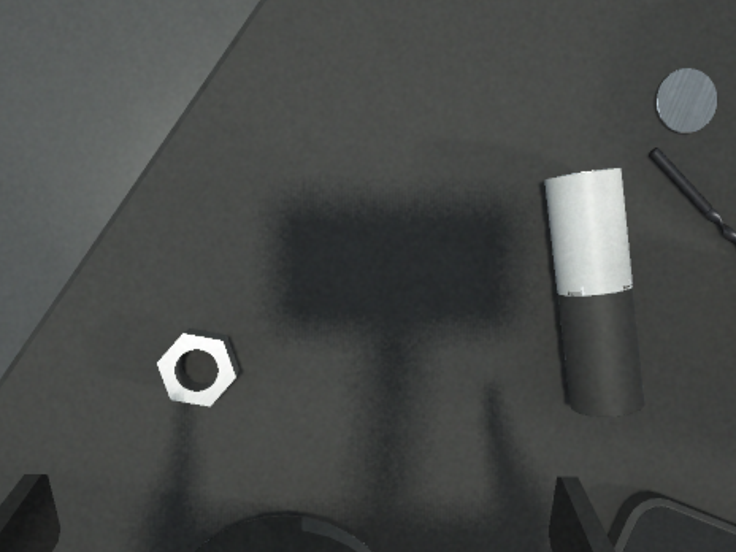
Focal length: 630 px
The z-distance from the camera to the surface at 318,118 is 186 mm.
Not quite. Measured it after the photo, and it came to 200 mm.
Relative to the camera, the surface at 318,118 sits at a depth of 200 mm.
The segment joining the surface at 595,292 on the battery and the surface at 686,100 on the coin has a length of 75 mm.
